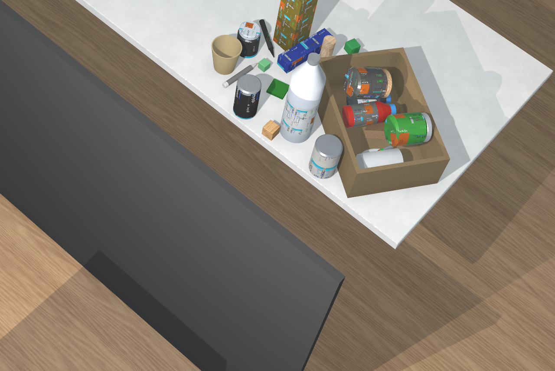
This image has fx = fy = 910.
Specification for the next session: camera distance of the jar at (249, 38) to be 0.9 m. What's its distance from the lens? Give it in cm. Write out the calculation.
Actual span ≈ 10.4 cm
Edges: (245, 57), (251, 21)
Span in the image = √((251 − 245)² + (57 − 21)²) = 36 px
Depth = focal length × actual span / span in the image = 910 × 10.4 / 36 = 262.9 cm
